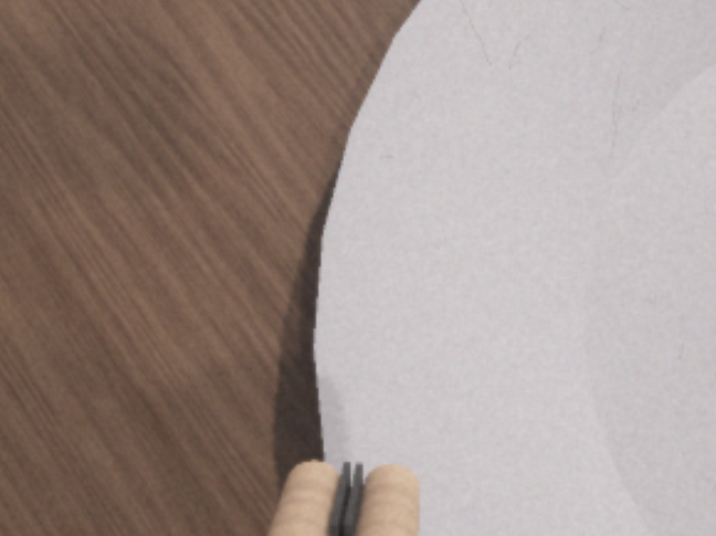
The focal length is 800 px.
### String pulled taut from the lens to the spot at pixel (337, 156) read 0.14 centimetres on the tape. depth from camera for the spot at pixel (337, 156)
Roughly 18 centimetres. The 0.14 centimetres figure must have the wrong number or unit.

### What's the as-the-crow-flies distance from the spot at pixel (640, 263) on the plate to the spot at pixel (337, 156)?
7 centimetres

